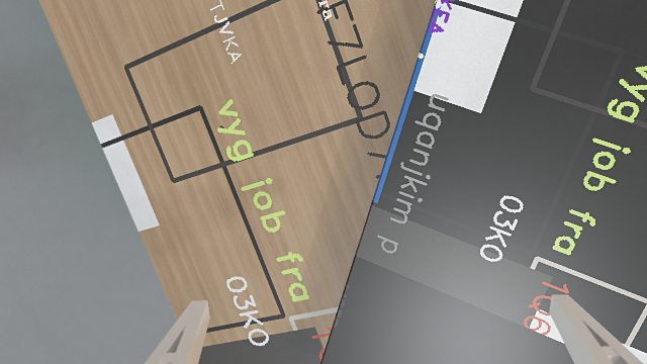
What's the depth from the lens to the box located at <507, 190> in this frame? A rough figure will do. 0.2 m
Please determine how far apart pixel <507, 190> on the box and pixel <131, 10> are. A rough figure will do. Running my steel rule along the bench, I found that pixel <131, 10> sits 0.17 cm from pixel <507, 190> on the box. I think there's been a mix-up: it looks like 0.17 m, not 0.17 cm.
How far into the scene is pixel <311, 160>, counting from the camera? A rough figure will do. 0.25 m
